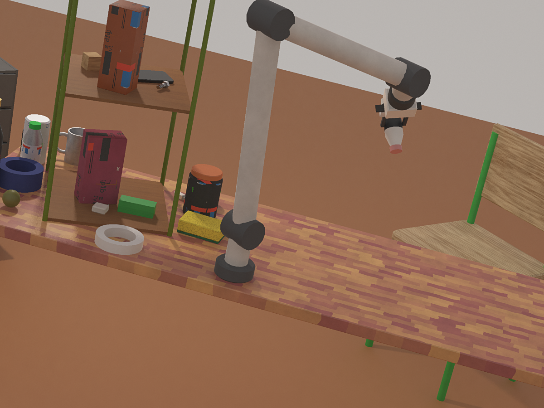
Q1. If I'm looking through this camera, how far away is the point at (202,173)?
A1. Roughly 3.05 m.

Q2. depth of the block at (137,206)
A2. 3.02 m, roughly.

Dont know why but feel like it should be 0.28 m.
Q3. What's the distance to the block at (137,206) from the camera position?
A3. Roughly 3.02 m.

